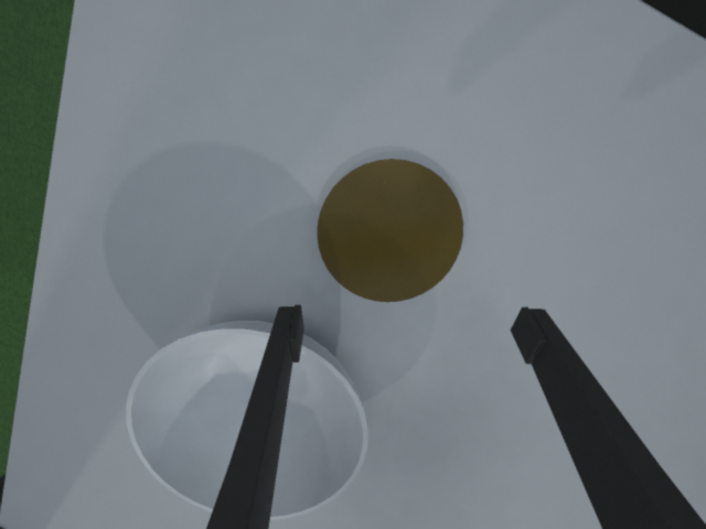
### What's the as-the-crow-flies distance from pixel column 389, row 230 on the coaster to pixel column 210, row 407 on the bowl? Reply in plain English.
18 centimetres or so.

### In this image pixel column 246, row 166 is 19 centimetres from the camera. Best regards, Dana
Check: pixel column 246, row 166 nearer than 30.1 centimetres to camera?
yes

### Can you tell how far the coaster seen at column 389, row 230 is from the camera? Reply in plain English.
The depth is 19.6 centimetres.

